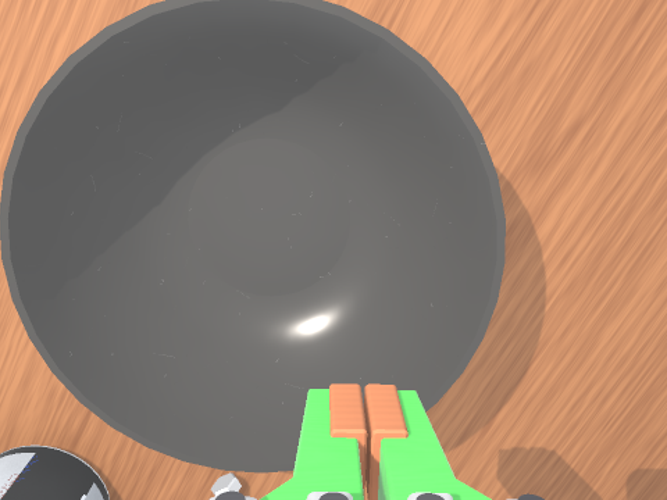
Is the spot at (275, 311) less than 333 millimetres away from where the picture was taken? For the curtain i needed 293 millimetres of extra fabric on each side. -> Yes.
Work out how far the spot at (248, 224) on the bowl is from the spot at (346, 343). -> About 66 millimetres, straight-line.
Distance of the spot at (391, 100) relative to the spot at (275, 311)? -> Somewhere around 106 millimetres.
